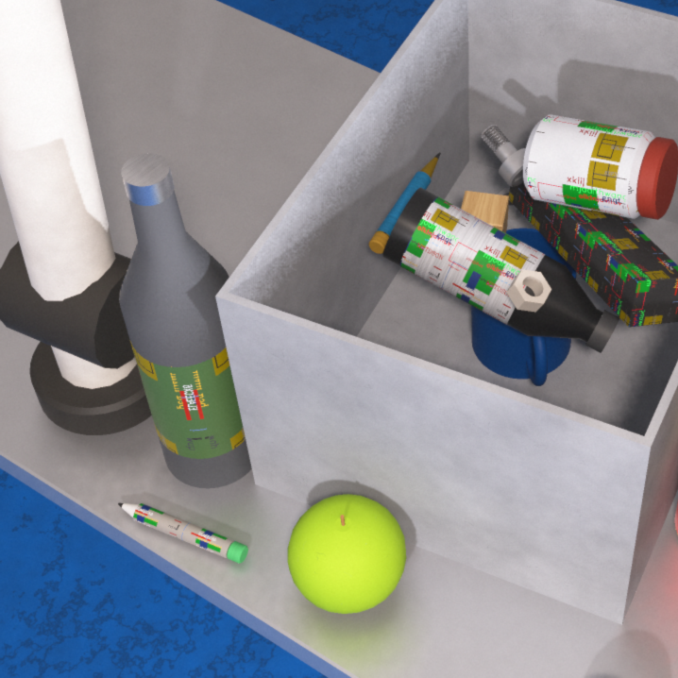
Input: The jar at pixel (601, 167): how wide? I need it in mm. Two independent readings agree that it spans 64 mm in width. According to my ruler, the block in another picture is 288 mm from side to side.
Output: 64 mm
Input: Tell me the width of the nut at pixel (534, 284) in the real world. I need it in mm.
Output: 30 mm
